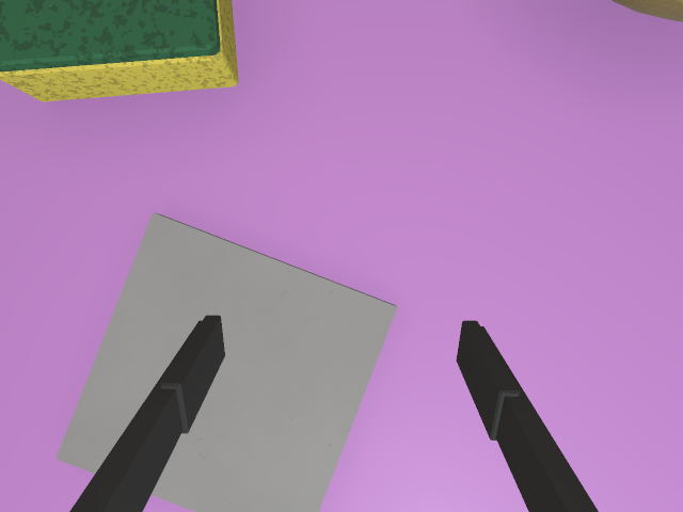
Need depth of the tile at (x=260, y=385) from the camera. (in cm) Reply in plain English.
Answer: It's 15.9 cm away.
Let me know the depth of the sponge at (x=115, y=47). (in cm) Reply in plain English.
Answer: Depth: 13.4 cm.
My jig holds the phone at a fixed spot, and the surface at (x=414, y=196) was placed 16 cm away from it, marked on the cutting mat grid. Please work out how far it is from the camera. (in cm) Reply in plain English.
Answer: The depth is 16 cm.
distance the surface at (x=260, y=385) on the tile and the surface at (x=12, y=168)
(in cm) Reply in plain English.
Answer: Straight line: 13.5 cm.
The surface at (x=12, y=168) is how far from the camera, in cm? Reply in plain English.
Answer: The camera is 15.8 cm from the surface at (x=12, y=168).
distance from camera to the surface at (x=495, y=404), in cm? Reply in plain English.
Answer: 9.5 cm.
